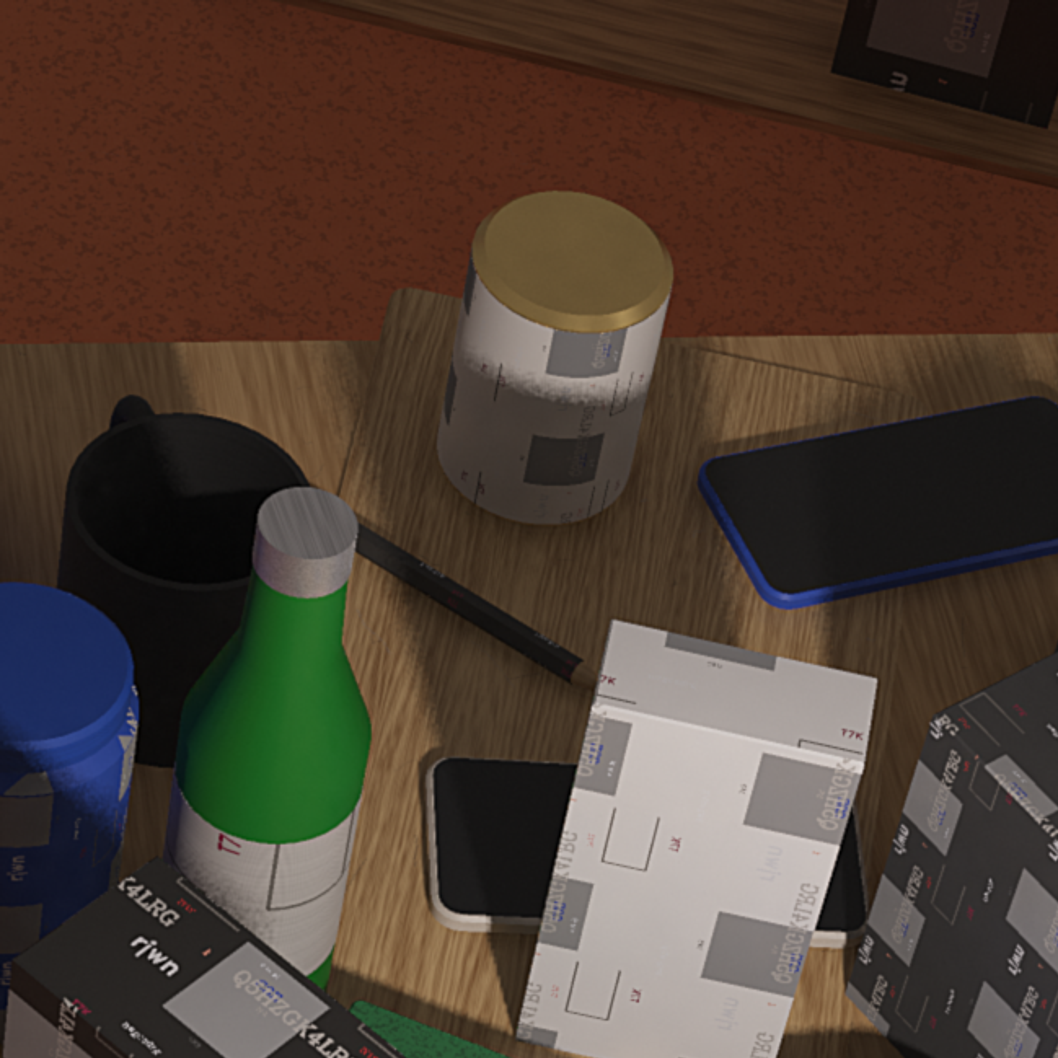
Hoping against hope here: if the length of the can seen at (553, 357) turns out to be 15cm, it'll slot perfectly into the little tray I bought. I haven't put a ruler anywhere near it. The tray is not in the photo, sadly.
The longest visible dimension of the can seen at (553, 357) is 13cm.
